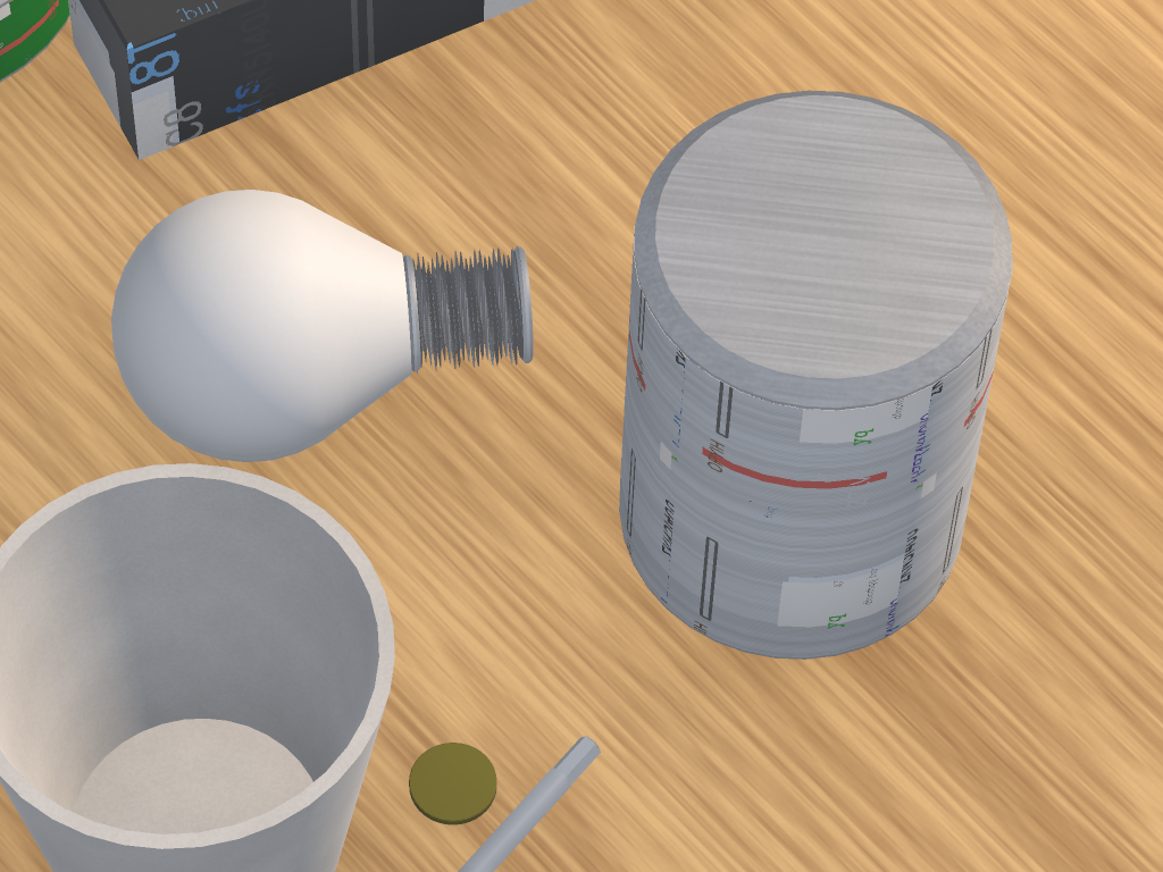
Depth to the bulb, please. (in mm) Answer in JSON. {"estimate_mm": 938}
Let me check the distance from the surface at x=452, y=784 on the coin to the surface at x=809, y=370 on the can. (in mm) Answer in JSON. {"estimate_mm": 132}
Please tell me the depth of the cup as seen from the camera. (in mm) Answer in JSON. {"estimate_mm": 932}
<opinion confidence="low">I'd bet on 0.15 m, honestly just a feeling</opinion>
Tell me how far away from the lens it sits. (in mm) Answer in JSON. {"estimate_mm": 932}
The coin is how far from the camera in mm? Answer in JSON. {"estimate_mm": 940}
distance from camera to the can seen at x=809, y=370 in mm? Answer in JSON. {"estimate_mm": 866}
